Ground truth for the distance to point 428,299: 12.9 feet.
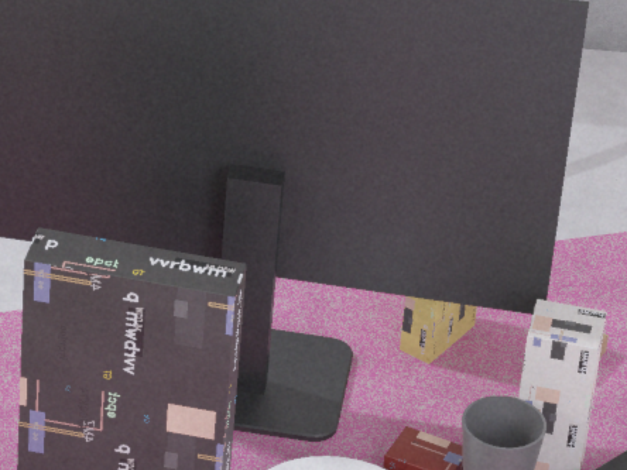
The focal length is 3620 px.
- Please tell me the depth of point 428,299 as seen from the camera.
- 12.9 feet
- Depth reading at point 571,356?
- 12.2 feet
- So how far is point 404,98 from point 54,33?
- 1.2 feet
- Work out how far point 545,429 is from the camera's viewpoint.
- 12.2 feet
